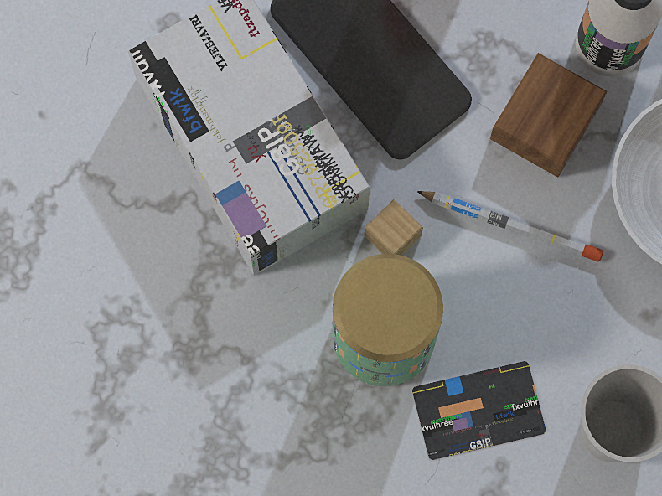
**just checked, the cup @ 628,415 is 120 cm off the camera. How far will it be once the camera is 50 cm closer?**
70 cm

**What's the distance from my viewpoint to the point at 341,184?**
approximately 118 cm

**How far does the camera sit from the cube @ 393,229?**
approximately 120 cm

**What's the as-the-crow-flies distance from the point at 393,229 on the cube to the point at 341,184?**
approximately 5 cm

